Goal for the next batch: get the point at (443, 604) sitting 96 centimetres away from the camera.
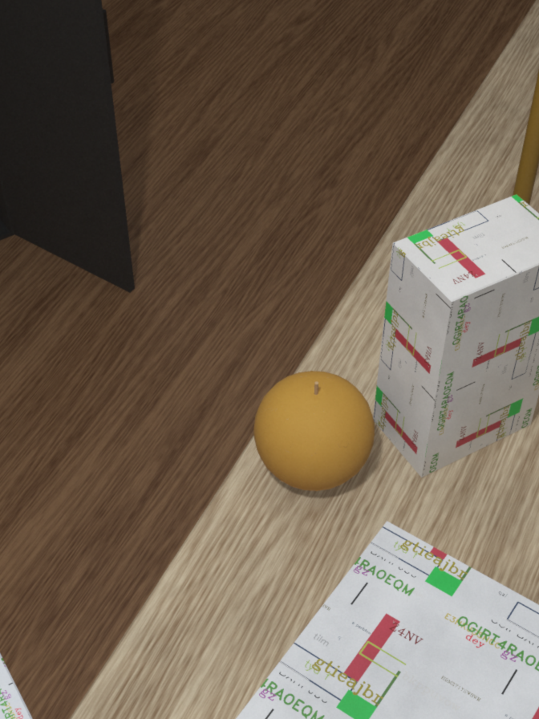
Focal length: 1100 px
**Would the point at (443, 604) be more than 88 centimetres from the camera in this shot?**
No

